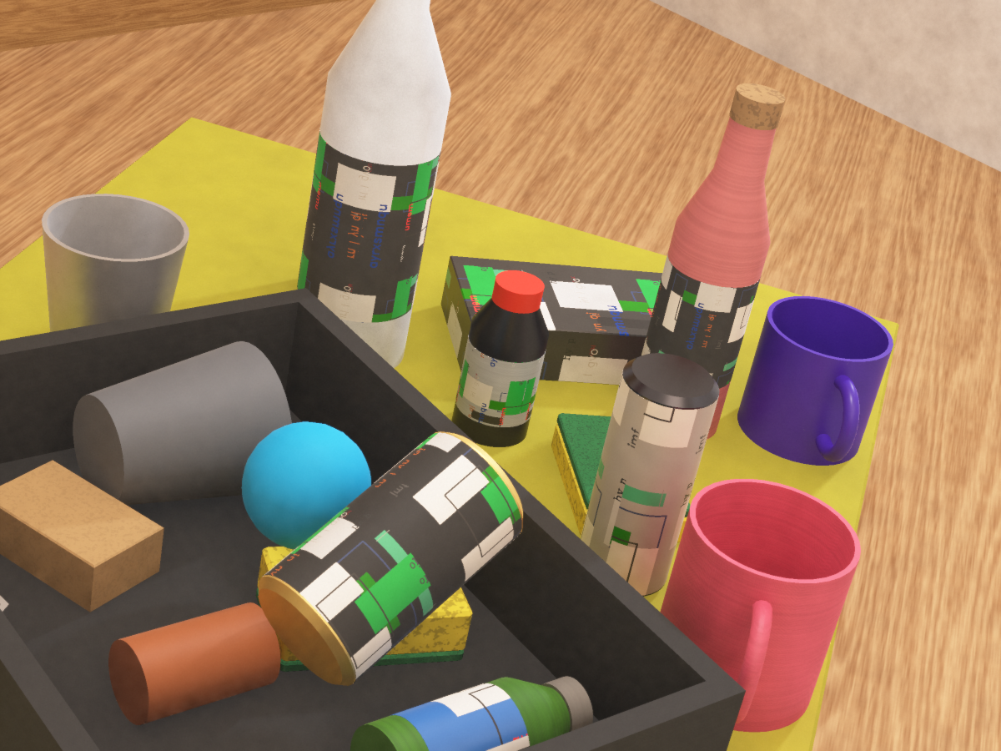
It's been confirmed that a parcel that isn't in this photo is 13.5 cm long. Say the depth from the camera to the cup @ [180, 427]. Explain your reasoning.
True size ≈ 11.8 cm
Edges: (81, 473), (286, 401)
Size in pixels = sqrt((286 - 81)^2 + (473 - 401)^2) = 217 px
Focal length ≈ 1850 px
Distance = focal length * true size / size in pixels = 1850 * 11.8 / 217 = 100.6 cm
